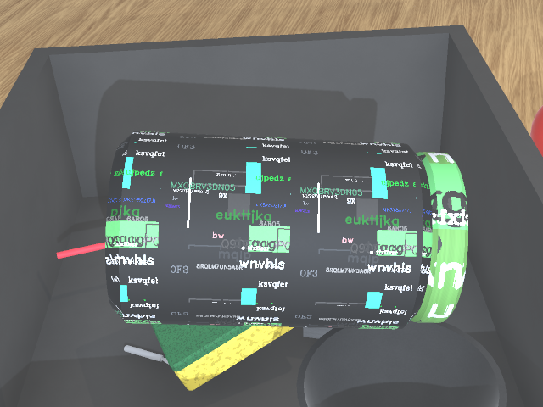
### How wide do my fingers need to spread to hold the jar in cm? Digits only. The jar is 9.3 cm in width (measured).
9.3

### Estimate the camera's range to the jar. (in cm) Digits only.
35.6

